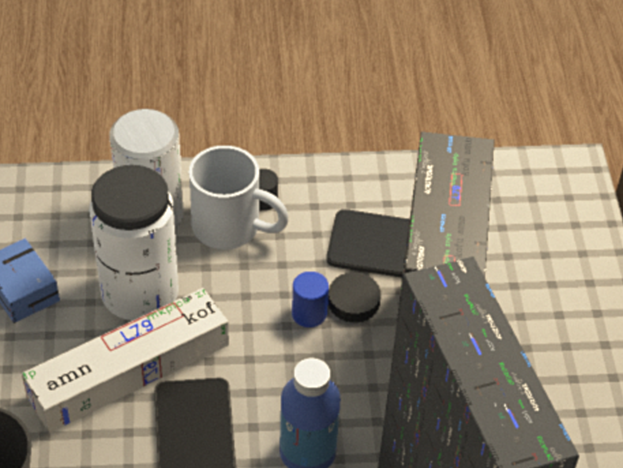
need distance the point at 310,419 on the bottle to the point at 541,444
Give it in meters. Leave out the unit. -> 0.282
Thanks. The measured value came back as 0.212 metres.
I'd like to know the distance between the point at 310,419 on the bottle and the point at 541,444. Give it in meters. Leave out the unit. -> 0.212
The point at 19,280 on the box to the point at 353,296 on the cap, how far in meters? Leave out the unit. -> 0.24
